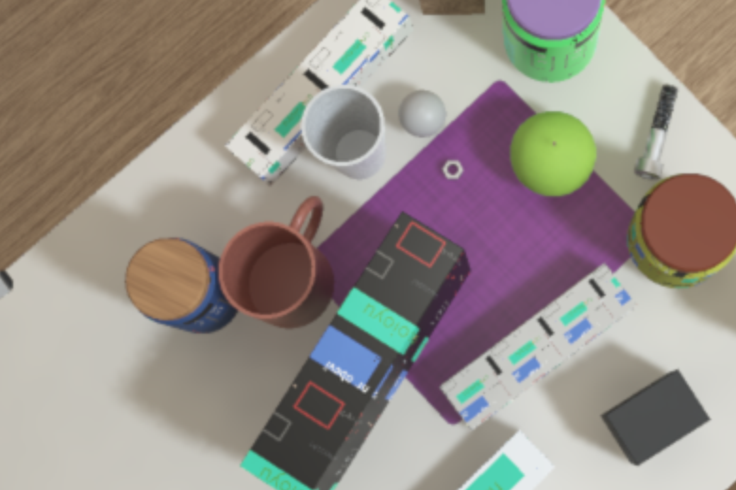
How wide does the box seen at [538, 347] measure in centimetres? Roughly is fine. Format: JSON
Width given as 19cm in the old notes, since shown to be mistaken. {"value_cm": 5}
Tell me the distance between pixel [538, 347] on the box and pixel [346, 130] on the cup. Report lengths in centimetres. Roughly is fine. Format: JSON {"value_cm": 26}
